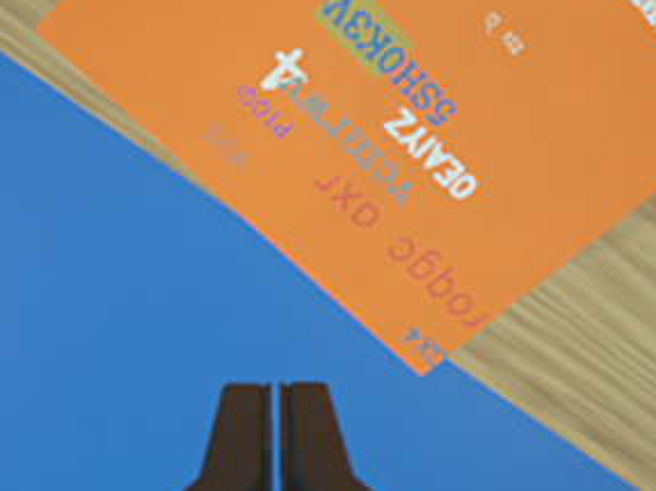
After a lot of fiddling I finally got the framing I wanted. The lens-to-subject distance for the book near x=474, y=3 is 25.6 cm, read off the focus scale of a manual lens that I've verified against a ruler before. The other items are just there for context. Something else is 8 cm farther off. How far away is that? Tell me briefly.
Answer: Going by the figure you gave, it's 33.6 cm.
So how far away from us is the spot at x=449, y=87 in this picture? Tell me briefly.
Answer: 26.9 cm.
